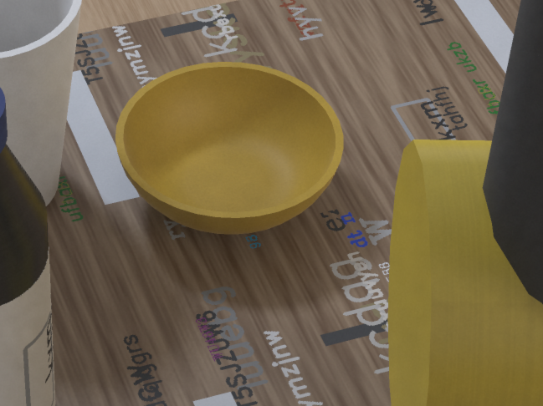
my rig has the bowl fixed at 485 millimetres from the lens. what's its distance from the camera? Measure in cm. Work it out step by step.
Depth = 48.5 cm, as given
Answer: 48.5 cm
